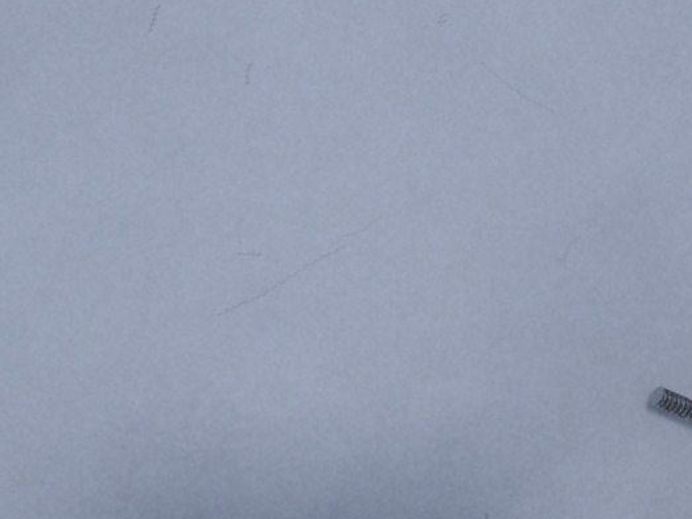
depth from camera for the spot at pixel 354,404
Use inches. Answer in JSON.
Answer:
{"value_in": 4.7}
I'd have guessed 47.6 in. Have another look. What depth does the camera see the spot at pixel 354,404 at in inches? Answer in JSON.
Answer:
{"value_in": 4.7}
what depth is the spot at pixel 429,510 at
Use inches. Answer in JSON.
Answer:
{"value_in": 4.8}
